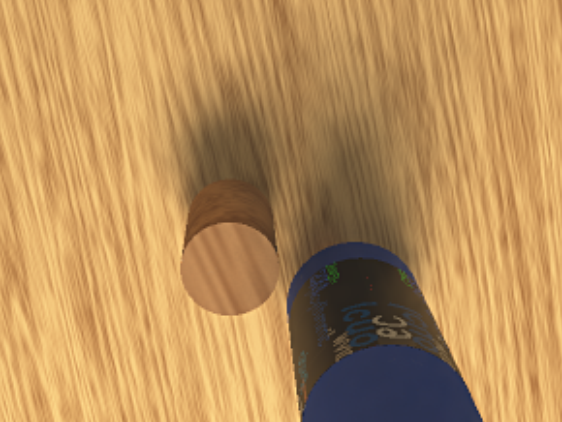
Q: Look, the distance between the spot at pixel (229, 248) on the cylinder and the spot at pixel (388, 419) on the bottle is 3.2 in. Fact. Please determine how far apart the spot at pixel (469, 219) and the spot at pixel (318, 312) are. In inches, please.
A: approximately 3.1 in
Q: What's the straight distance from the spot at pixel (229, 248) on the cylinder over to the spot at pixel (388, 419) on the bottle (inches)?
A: 3.2 in
